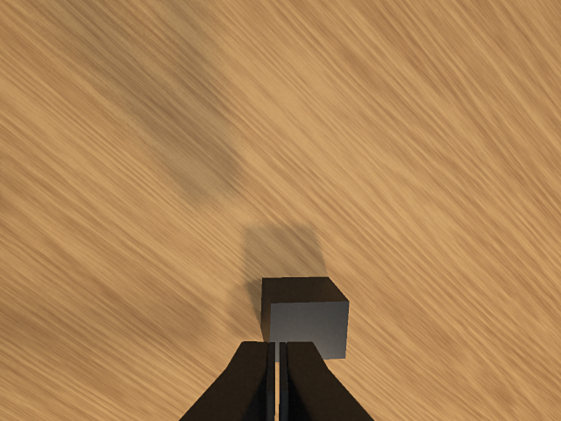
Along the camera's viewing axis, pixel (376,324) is 17.2cm out.
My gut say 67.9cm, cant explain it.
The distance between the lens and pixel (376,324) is 17.2cm.
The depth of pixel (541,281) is 18.3cm.
